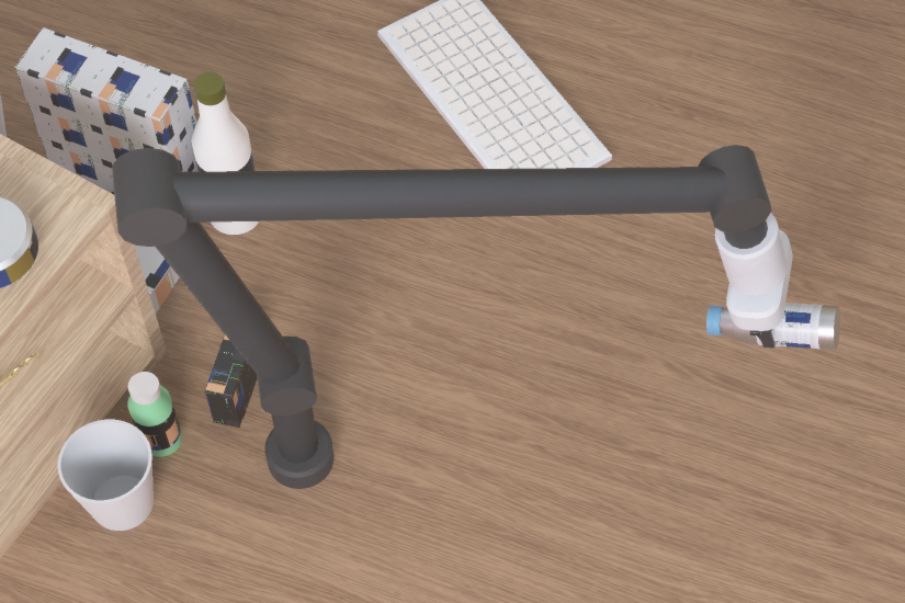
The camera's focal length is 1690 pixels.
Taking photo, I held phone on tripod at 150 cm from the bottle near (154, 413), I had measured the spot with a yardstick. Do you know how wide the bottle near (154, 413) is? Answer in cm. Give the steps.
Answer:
Depth = 150.0 cm (from the question)
Endpoints: (132, 421), (174, 407)
Size in the image = sqrt((174 - 132)^2 + (421 - 407)^2) = 44 px
Actual size = depth * size in the image / focal length = 150.0 * 44 / 1690 = 3.9 cm
